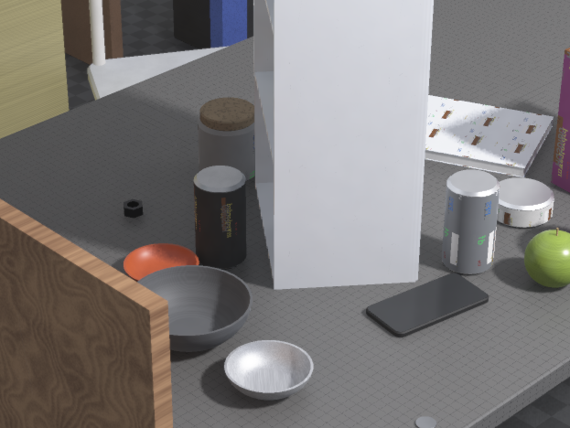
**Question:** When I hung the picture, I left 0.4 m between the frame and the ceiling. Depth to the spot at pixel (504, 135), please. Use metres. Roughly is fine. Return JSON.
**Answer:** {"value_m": 2.3}

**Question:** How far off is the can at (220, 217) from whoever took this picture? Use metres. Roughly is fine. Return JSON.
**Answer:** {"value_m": 2}

